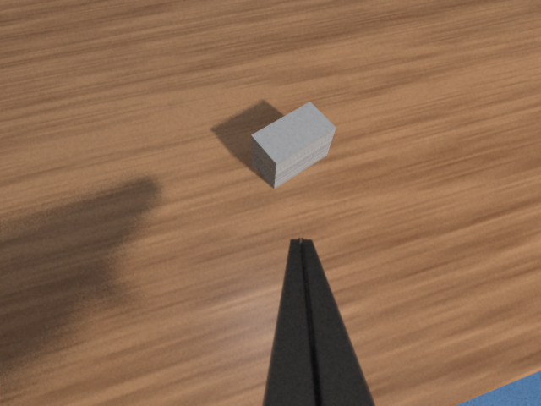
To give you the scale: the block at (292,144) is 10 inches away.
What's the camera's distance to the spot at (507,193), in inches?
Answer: 11 inches
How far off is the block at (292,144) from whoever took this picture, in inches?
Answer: 10 inches
